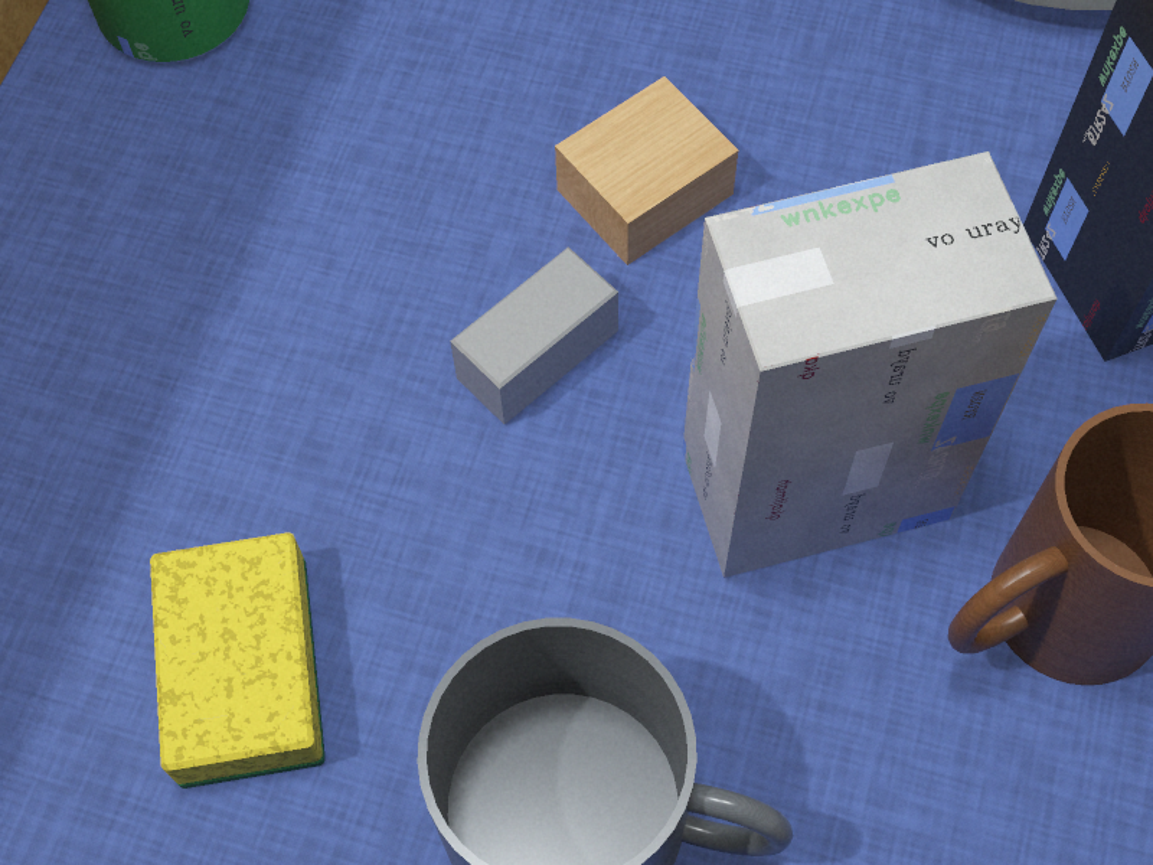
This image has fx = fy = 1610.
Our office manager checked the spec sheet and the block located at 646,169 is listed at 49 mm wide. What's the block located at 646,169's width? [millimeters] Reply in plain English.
49 mm, as you mentioned.
